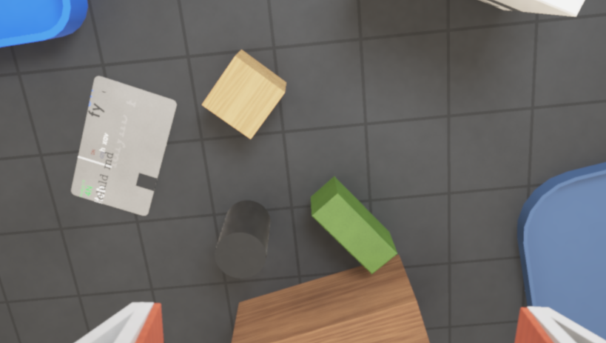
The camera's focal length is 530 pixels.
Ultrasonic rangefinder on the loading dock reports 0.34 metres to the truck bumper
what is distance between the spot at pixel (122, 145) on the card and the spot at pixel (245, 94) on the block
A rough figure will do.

0.1 metres.

